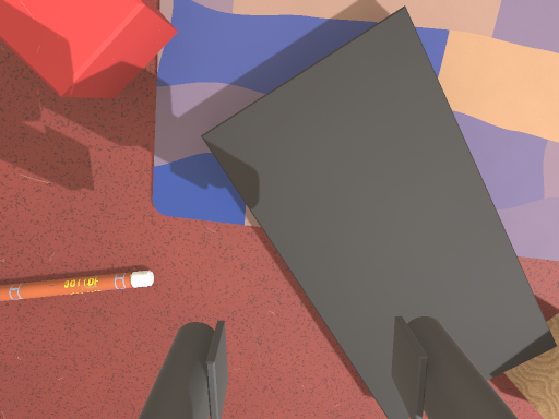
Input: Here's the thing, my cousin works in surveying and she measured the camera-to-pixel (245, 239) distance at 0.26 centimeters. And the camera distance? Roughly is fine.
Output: About 22 centimeters, going by the photo. Is 0.26 centimeters a typo?
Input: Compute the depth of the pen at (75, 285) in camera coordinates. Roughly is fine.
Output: Approximately 22 centimeters
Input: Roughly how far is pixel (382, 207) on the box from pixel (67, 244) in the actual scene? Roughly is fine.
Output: Approximately 18 centimeters
